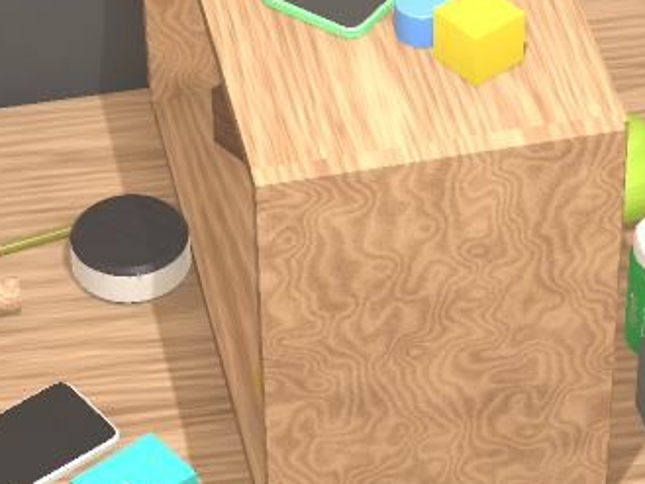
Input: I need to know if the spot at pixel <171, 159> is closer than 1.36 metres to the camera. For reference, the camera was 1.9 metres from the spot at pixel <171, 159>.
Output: no
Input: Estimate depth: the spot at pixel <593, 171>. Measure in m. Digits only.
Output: 1.55
